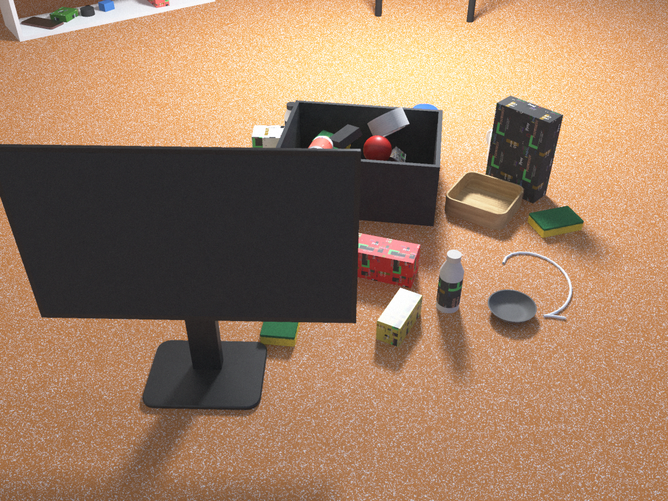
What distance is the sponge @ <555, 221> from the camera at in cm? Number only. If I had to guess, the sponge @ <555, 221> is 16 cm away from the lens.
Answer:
172
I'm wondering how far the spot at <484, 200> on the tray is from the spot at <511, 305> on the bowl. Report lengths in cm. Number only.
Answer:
41
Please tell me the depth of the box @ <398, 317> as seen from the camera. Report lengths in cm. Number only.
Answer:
141
